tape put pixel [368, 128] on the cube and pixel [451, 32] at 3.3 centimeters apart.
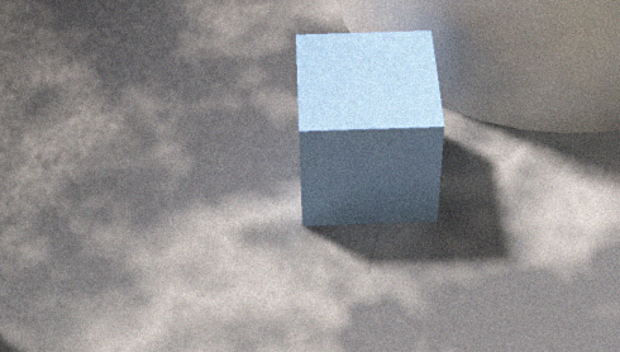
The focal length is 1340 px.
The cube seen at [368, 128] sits 21.7 centimeters from the camera.
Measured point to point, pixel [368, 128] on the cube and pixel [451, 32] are 3.3 centimeters apart.
